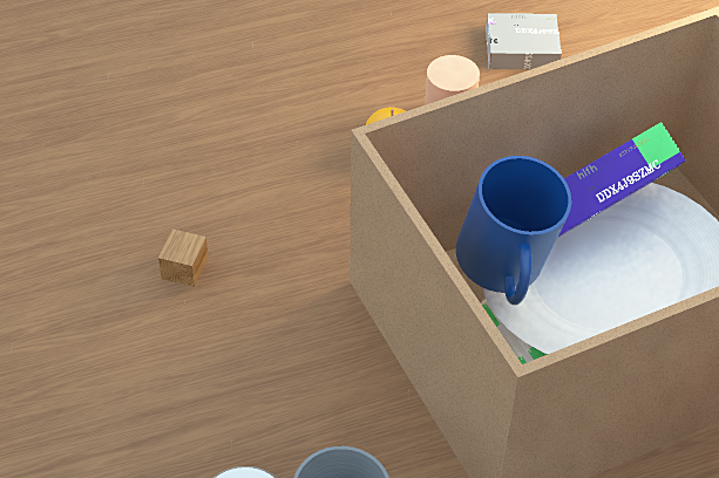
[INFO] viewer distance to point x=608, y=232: 1.39 metres
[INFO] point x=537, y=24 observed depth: 1.67 metres
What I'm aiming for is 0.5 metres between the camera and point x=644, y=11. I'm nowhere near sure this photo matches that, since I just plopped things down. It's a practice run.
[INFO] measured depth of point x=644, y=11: 1.73 metres
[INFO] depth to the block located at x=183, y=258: 1.42 metres
